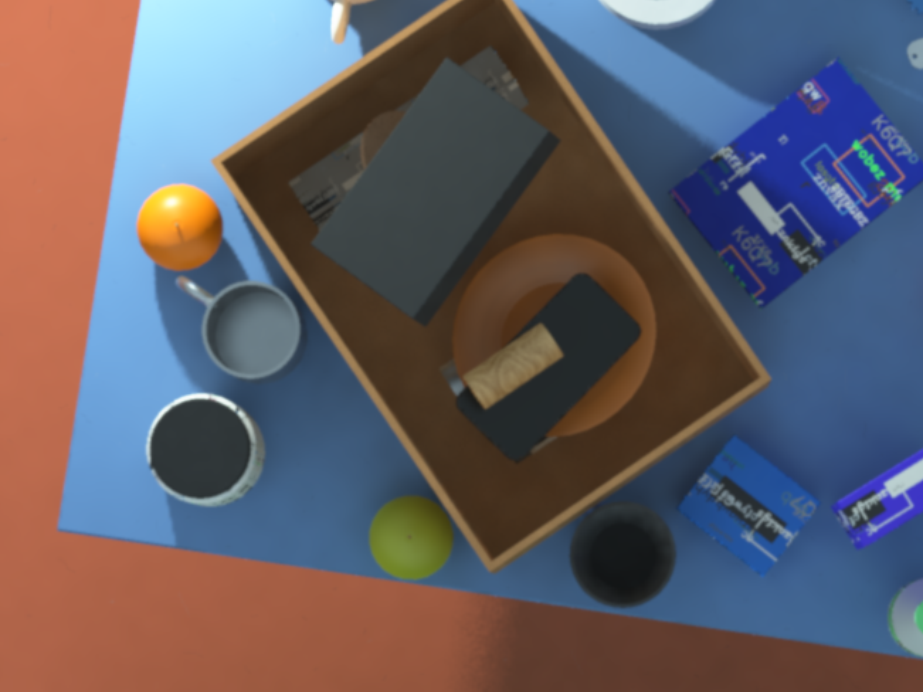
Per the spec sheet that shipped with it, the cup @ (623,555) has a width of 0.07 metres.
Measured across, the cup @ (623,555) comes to 0.07 metres.
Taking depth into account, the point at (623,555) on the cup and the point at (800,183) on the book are 0.28 metres apart.
